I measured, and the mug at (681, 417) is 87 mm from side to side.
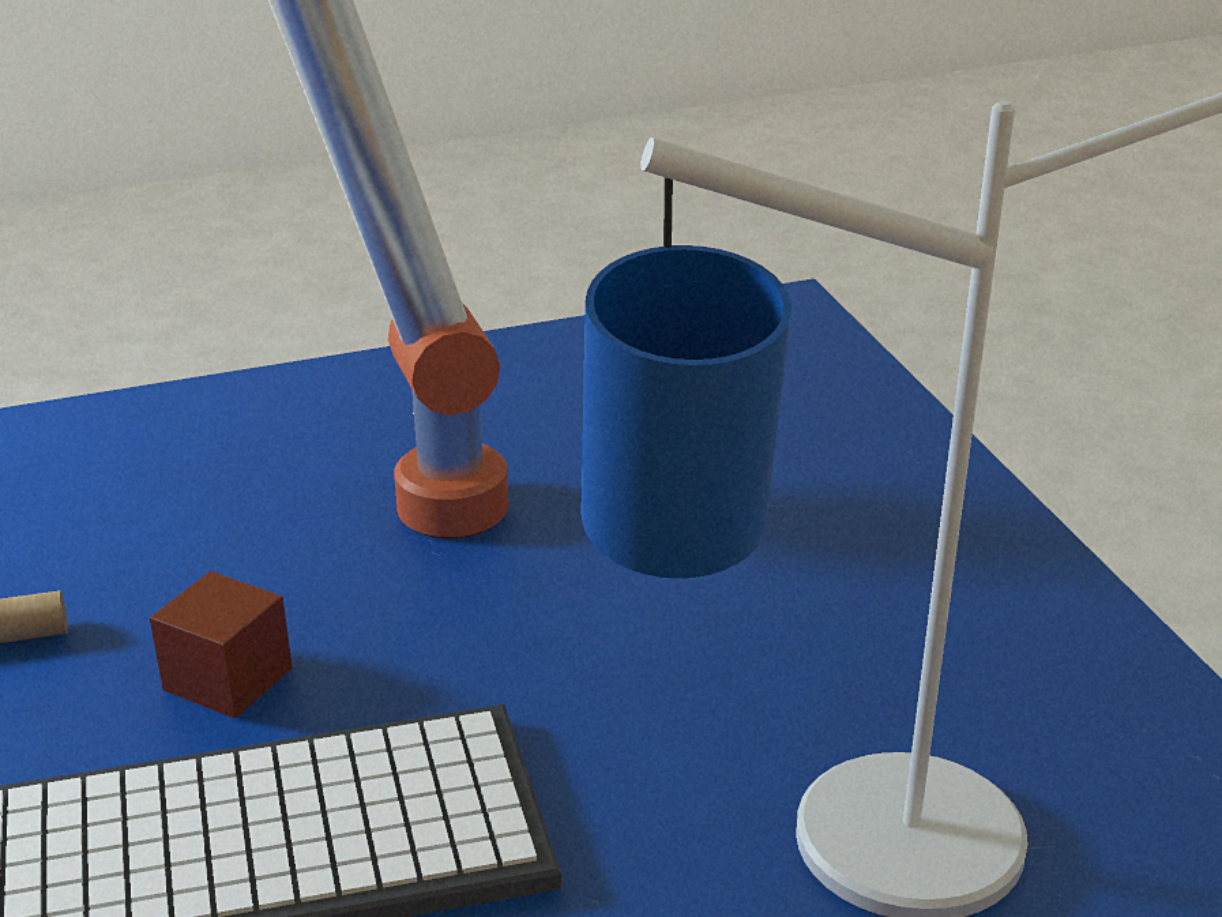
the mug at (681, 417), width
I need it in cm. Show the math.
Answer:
Physical size ≈ 8.7 cm (as stated)
There's nothing to calculate: the width is 8.7 cm.
